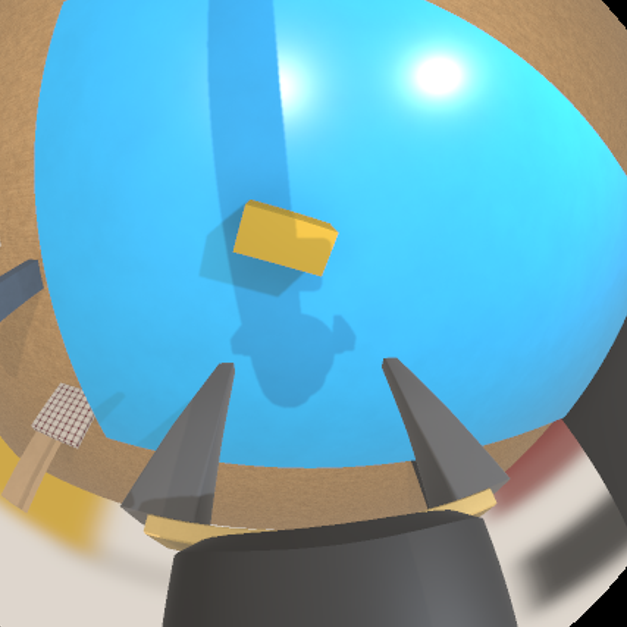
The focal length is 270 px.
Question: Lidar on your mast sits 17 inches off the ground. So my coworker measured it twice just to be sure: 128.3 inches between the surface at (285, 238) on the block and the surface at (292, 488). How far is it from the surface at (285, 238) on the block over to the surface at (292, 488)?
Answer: 128.3 inches

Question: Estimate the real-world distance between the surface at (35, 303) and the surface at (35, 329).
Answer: 11.3 inches

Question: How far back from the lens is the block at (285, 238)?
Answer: 7.9 inches

